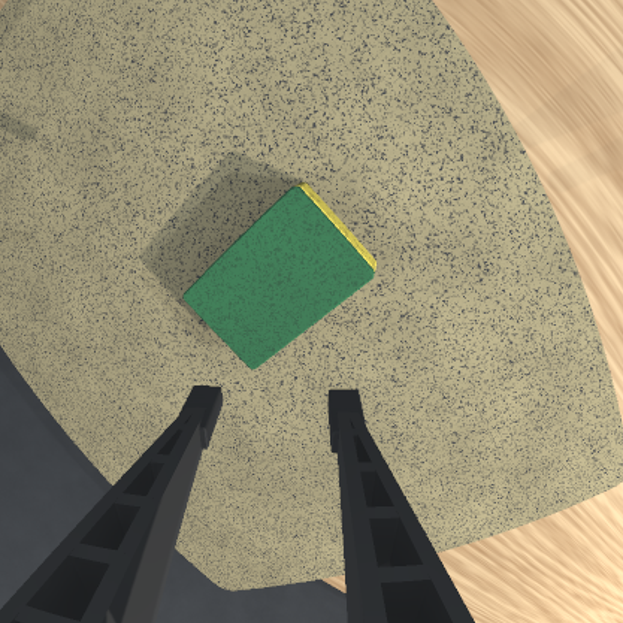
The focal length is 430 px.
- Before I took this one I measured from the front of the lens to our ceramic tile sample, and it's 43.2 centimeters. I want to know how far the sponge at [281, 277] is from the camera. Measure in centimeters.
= 23.7
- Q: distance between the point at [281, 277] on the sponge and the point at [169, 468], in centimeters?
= 15.6
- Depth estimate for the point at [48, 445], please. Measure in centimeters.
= 55.2
